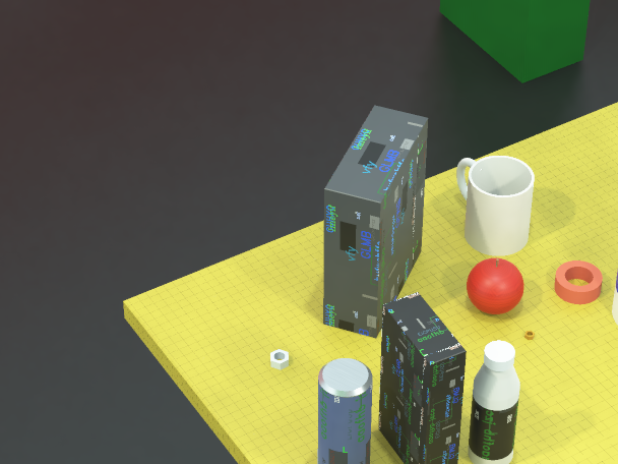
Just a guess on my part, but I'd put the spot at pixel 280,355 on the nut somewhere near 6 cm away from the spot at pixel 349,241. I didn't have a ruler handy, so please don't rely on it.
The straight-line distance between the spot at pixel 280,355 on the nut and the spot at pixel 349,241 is 15 cm.
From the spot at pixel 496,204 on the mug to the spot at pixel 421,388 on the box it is 36 cm.
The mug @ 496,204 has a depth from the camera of 215 cm.
